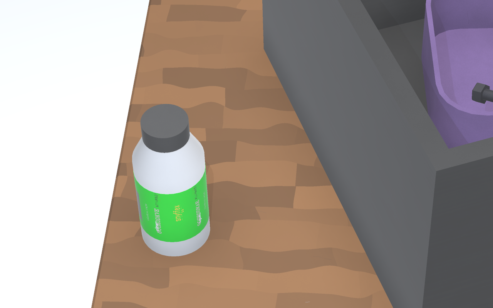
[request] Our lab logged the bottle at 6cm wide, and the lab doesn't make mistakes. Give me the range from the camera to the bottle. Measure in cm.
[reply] 114cm.
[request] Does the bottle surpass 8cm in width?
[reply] Nope.
